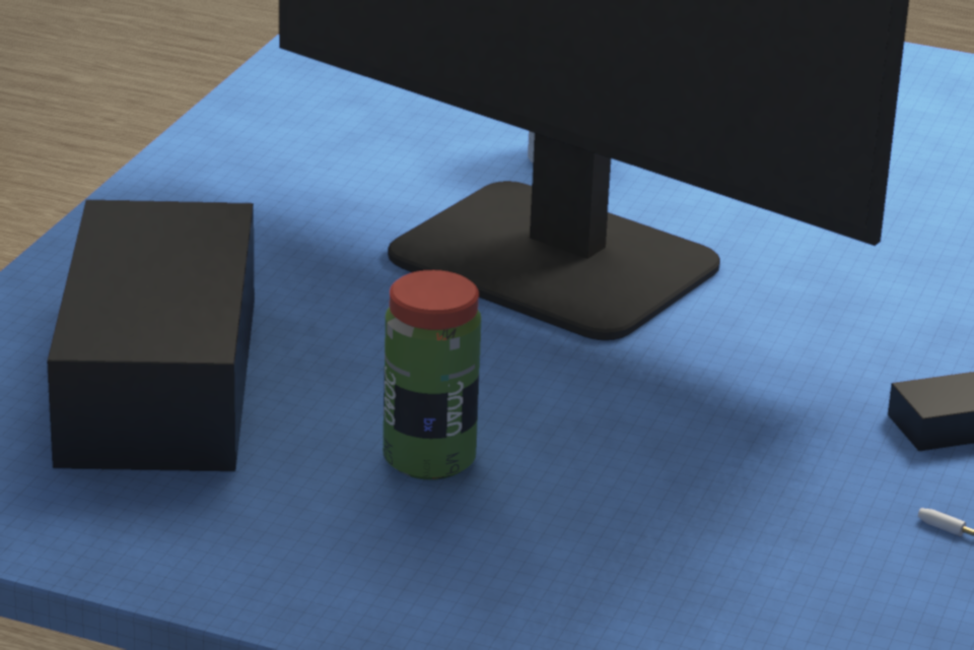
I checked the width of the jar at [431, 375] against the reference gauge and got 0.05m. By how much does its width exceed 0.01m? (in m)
It works out to 0.04m.
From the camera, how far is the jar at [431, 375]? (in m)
1.43m.
